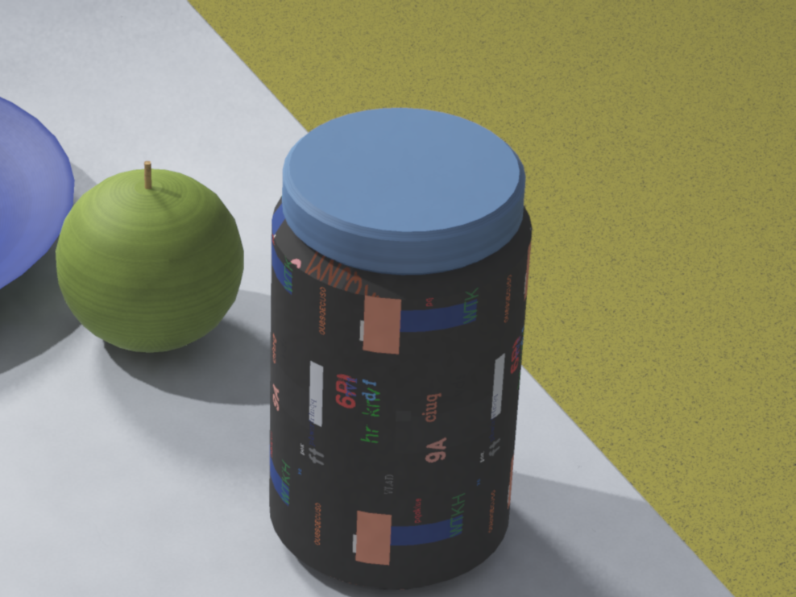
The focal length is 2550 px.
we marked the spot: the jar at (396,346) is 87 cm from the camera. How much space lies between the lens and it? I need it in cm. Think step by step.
Distance from the camera = 87.0 cm (your figure)
So the depth is 87.0 cm.
